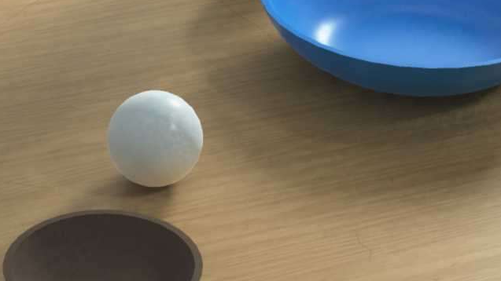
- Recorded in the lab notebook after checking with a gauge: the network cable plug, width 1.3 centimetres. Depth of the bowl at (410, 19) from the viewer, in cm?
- about 92.8 centimetres
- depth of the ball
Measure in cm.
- about 79.5 centimetres
